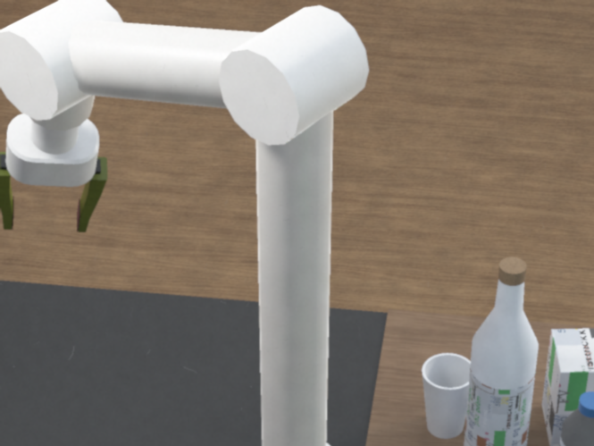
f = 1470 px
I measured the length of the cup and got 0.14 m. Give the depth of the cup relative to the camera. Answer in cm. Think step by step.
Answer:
Real size ≈ 14.0 cm (as stated)
Edge pixels: (441, 437), (447, 353)
Apparent size = sqrt((447 - 441)^2 + (437 - 353)^2) = 84 px
Distance from the camera = focal length * real size / apparent size = 1470 * 14.0 / 84 = 245.0 cm
